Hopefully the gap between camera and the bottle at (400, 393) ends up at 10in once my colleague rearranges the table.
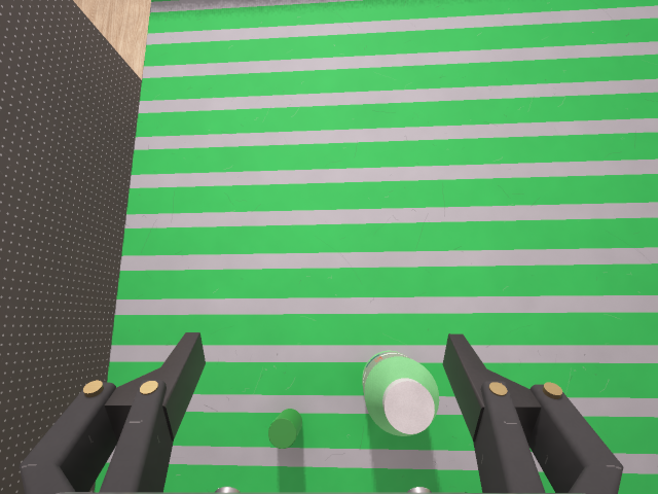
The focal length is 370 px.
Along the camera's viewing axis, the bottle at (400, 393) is 8.9in out.
